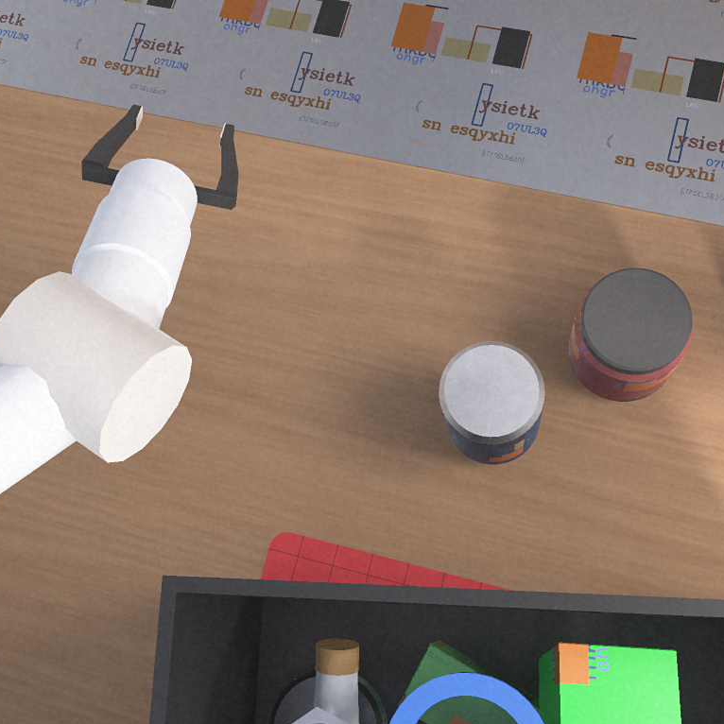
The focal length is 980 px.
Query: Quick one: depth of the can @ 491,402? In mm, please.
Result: ~687 millimeters
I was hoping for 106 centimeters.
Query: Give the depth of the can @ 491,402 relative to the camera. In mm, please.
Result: ~687 millimeters
